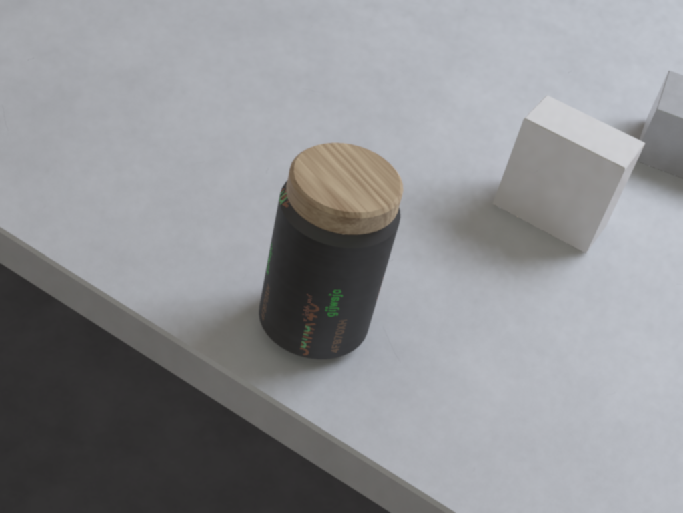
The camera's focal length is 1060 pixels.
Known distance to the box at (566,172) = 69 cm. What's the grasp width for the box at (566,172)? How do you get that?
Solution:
Distance from the camera: about 69.0 cm (given)
Opposite edges: (513, 148), (618, 199)
Apparent span = sqrt((618 - 513)^2 + (199 - 148)^2) = 117 px
Actual span = distance from the camera * apparent span / focal length = 69.0 * 117 / 1060 = 7.6 cm
